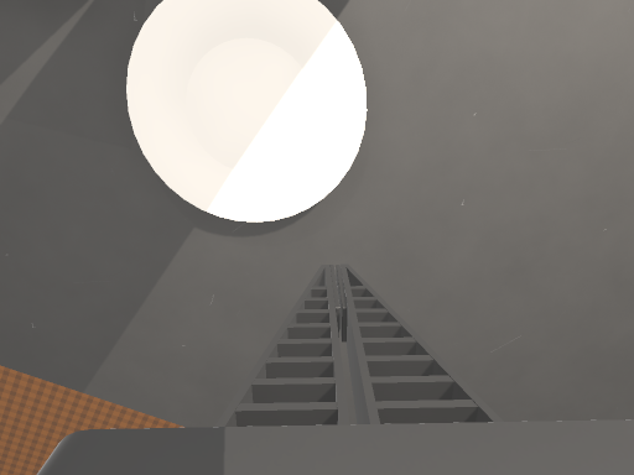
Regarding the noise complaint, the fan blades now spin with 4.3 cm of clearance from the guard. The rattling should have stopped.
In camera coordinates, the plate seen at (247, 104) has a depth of 29.2 cm.
